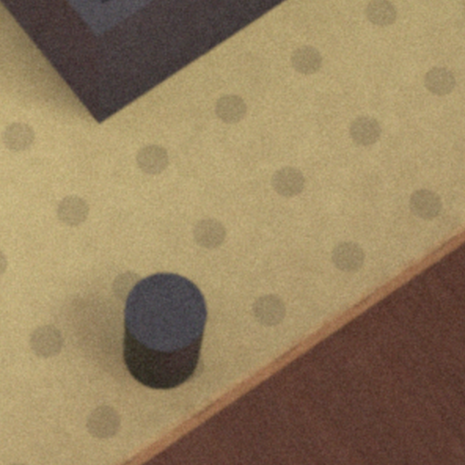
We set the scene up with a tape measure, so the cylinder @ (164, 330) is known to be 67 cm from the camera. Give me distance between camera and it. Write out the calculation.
Depth = 67.0 cm (from the question)
No estimate is needed, so the answer is 67.0 cm.
